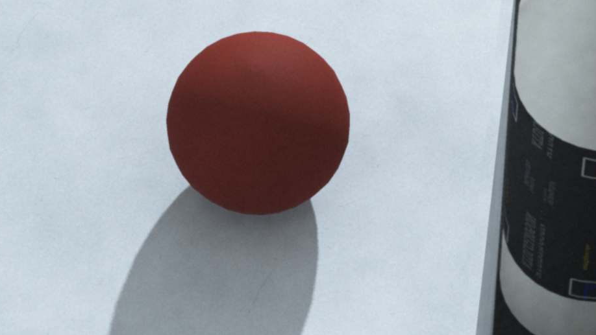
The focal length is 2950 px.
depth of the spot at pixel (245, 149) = 35 inches.
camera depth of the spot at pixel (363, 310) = 36 inches.
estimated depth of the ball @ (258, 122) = 35 inches.
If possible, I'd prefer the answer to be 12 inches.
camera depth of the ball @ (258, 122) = 35 inches.
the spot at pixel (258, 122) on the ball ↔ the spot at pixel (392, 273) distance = 3 inches.
